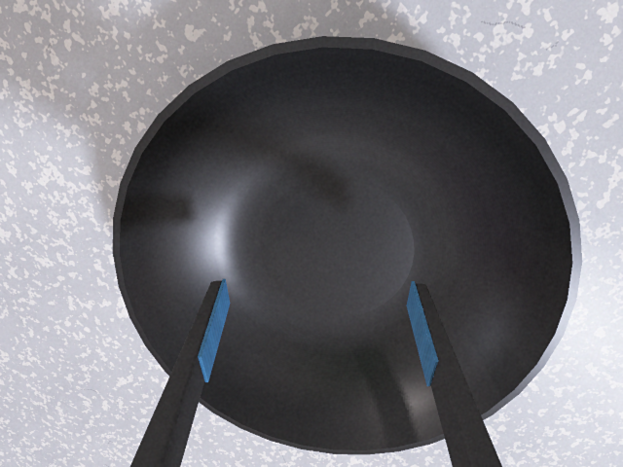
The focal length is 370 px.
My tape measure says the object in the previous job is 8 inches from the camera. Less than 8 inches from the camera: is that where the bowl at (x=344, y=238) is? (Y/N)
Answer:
Y
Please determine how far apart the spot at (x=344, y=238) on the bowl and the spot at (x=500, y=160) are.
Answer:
3 inches
